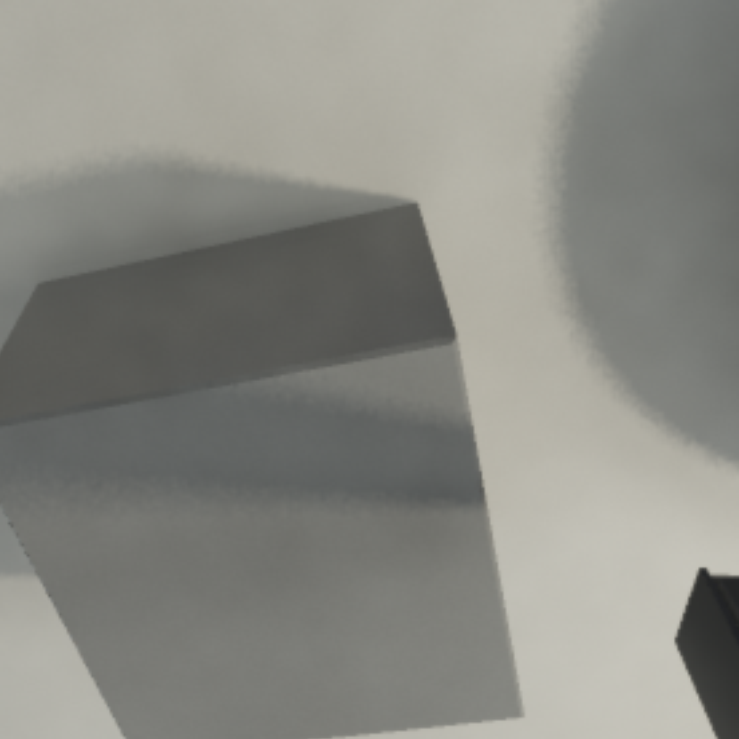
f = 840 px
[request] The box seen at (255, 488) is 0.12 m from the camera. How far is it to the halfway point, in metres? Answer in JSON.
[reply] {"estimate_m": 0.06}
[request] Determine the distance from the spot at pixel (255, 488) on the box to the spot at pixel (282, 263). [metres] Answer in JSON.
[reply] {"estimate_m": 0.036}
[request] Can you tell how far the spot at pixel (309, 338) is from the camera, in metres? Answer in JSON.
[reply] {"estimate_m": 0.113}
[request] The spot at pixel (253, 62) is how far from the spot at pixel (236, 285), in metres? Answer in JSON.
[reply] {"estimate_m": 0.035}
